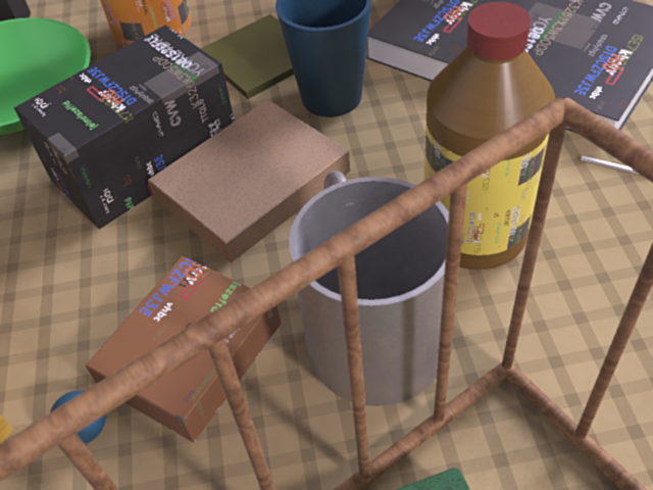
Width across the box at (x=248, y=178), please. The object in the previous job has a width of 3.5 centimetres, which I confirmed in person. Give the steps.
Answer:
Distance from the camera ≈ 51.3 cm
Opposite edges: (186, 224), (311, 127)
Apparent size = √((311 − 186)² + (224 − 127)²) = 158 px
Focal length ≈ 750 px
Physical size = distance from the camera × apparent size / focal length = 51.3 × 158 / 750 = 10.8 cm
